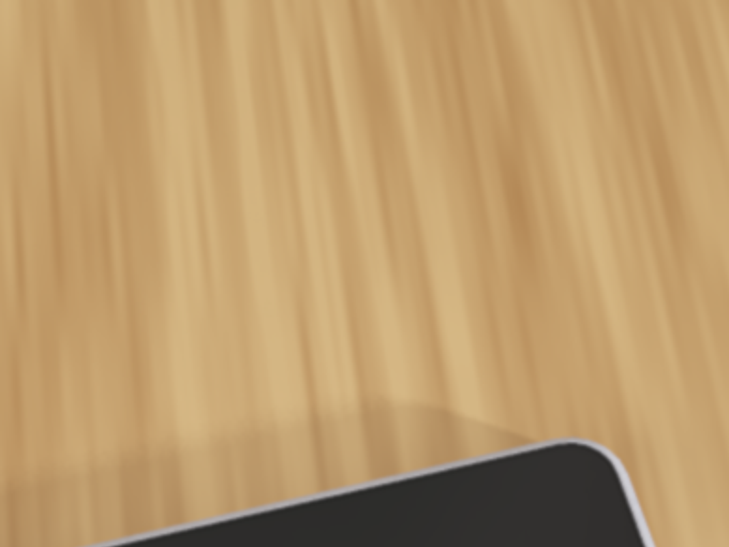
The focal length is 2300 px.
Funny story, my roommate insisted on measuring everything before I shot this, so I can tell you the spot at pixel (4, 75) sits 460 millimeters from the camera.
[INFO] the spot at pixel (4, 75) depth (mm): 460
